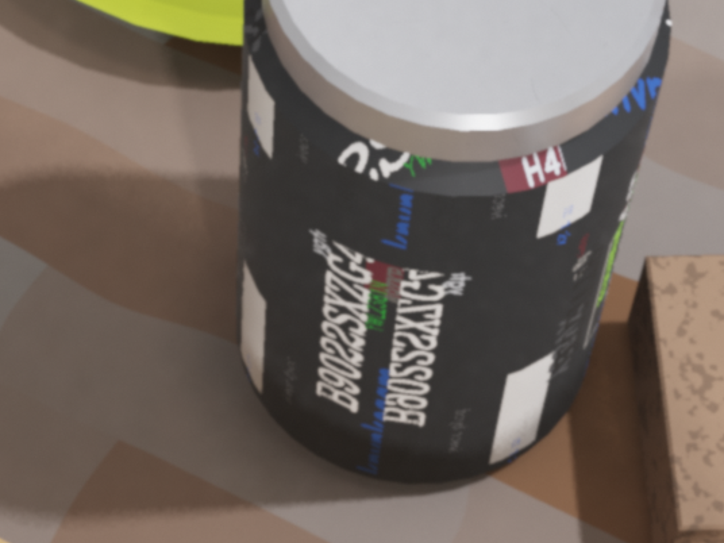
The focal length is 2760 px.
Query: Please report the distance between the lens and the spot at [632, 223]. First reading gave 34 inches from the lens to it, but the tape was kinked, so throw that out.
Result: 26.9 inches
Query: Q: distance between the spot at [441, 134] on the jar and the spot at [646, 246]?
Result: 6.9 inches
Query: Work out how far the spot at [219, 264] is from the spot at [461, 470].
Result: 3.3 inches
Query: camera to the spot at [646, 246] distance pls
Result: 26.7 inches
